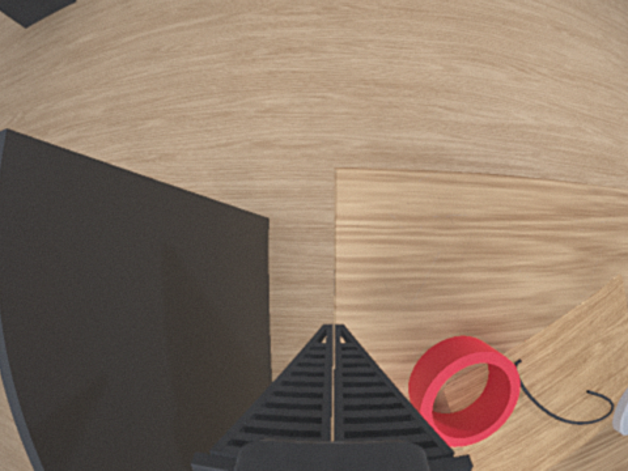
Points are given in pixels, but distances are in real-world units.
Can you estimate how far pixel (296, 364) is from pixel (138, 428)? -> Measured point to point, pixel (138, 428) and pixel (296, 364) are 0.305m apart.
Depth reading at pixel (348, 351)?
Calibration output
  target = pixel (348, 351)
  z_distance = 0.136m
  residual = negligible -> Pixel (348, 351) has a depth from the camera of 0.136m.
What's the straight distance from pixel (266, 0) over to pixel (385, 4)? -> Pixel (266, 0) and pixel (385, 4) are 0.522m apart.
